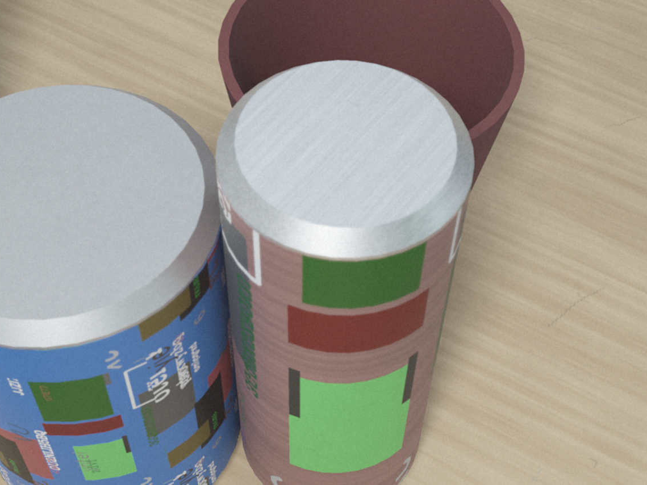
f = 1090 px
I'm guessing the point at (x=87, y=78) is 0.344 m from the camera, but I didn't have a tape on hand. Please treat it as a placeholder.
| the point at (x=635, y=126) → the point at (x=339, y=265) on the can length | 0.23 m. |
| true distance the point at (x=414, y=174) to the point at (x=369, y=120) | 0.017 m. |
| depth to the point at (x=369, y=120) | 0.224 m. |
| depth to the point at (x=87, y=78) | 0.414 m. |
